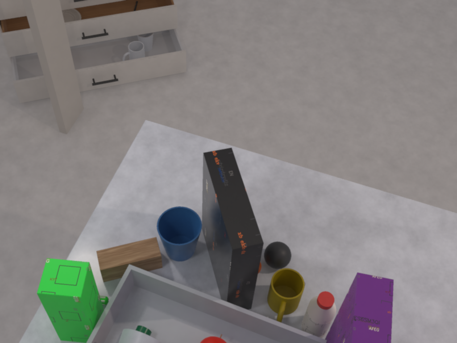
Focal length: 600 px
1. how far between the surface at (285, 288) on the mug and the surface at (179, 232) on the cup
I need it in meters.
0.252 m
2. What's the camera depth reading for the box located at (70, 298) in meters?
0.988 m
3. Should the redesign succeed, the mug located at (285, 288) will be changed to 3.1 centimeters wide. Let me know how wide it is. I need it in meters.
0.063 m
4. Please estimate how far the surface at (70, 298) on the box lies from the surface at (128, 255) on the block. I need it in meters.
0.231 m
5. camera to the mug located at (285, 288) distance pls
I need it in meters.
1.237 m
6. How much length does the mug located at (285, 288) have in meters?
0.093 m
